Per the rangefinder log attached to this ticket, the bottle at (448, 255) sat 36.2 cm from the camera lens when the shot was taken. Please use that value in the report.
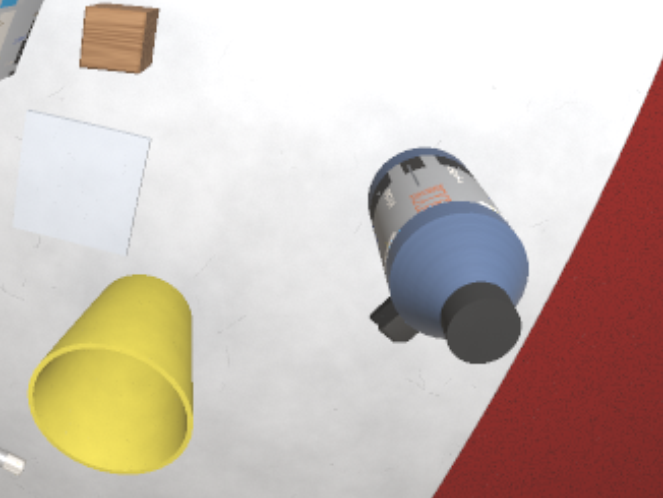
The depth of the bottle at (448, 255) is 36.2 cm.
